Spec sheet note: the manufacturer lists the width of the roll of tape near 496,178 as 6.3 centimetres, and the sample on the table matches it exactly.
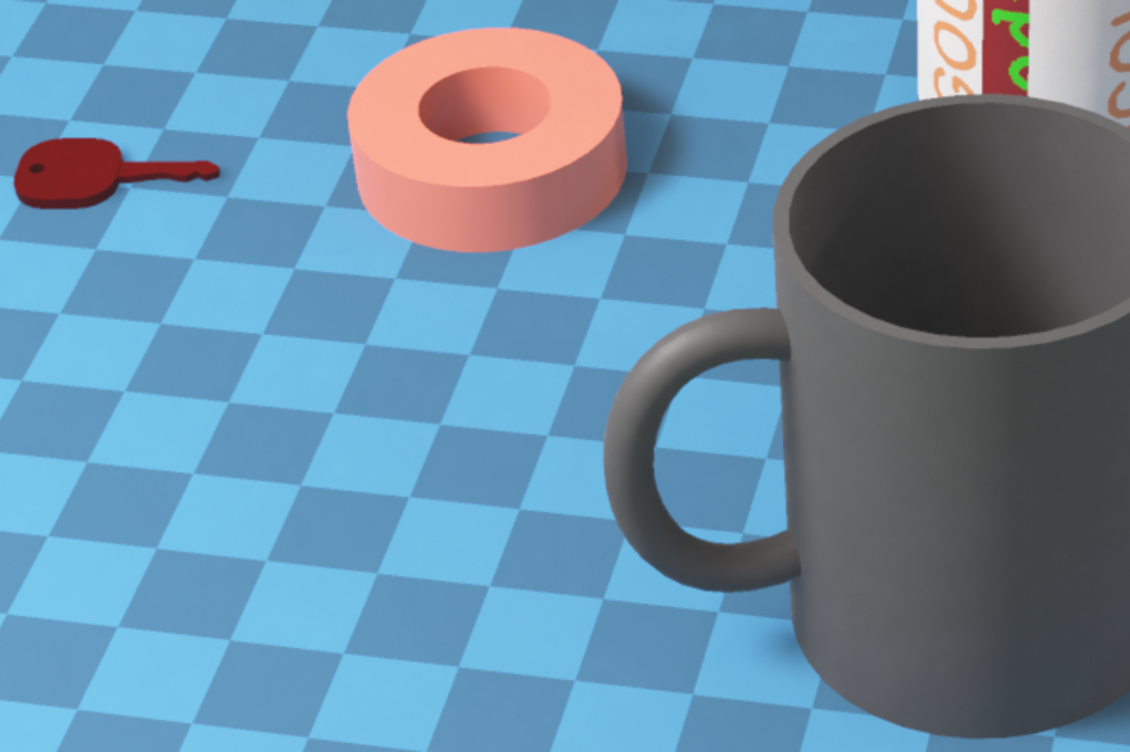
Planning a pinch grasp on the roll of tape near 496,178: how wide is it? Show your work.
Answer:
Real size ≈ 6.3 cm (from the question)
No estimate is needed, so the answer is 6.3 cm.
